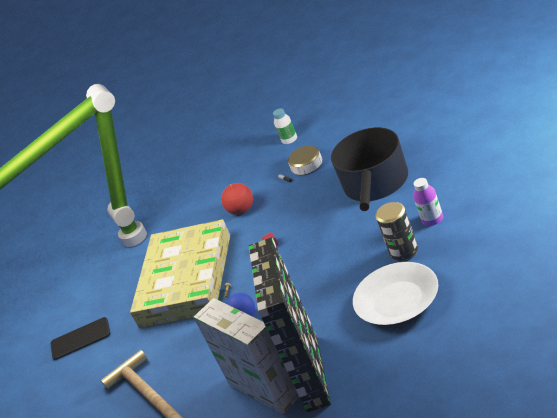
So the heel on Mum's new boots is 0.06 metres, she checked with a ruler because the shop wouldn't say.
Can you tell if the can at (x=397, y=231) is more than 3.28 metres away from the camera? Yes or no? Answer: No
